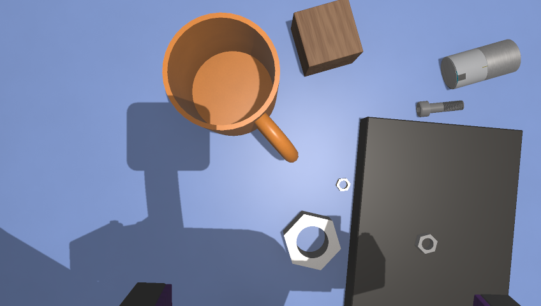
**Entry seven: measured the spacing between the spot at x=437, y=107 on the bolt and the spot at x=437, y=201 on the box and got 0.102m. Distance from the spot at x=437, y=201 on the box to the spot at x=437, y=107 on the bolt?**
0.102m

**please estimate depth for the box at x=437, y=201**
0.433m

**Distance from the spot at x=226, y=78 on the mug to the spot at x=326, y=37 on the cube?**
0.119m

